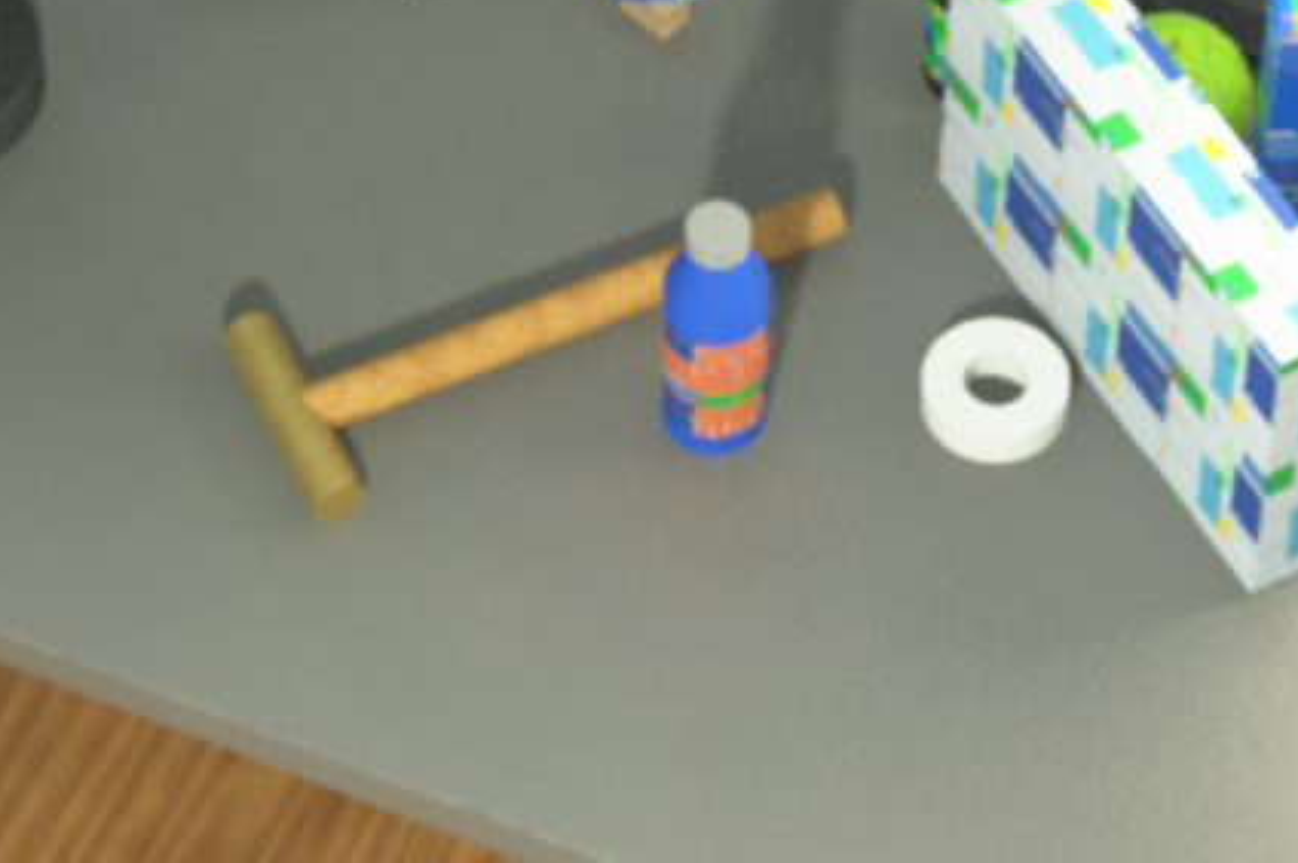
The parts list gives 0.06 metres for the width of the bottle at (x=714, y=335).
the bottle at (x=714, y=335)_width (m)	0.06
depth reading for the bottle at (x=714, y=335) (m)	4.71
